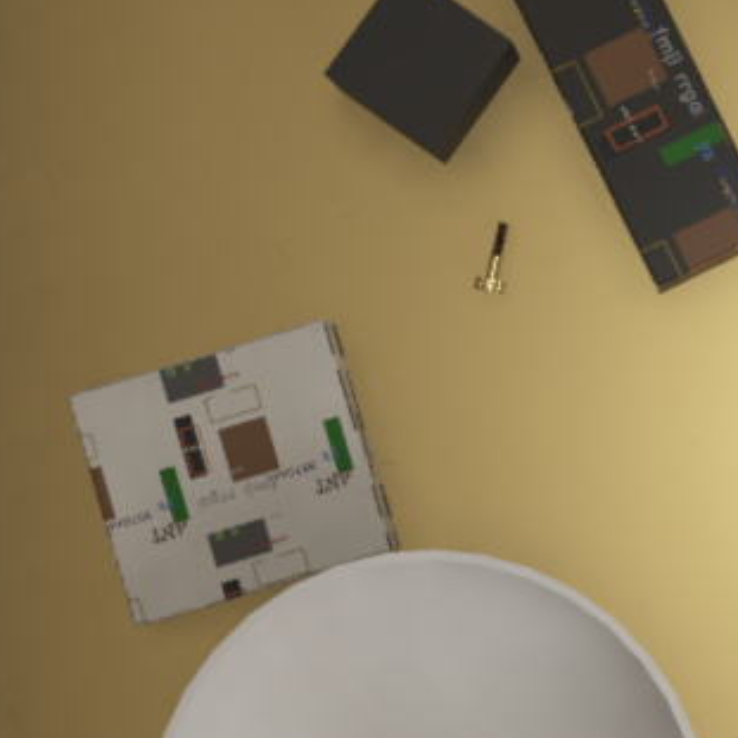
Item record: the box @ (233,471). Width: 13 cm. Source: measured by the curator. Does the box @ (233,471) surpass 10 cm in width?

yes

